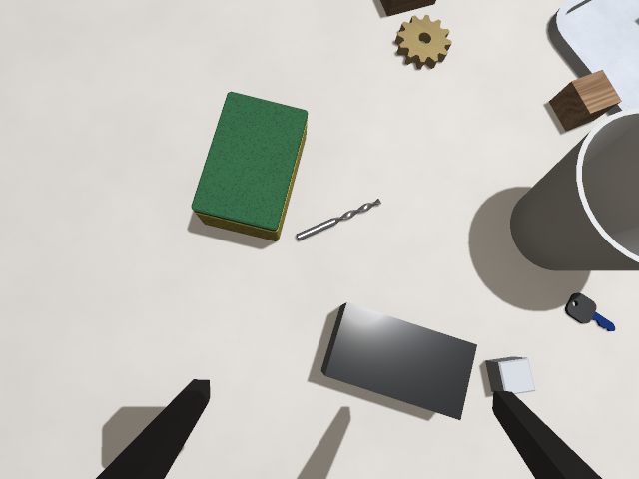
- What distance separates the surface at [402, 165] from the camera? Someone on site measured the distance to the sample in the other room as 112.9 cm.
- 31.8 cm or so.
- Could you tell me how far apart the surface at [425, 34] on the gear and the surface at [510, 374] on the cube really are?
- I get 26.4 cm.
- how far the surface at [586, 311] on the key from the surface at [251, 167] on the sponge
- Around 25.7 cm.
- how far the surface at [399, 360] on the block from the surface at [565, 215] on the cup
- About 12.6 cm apart.
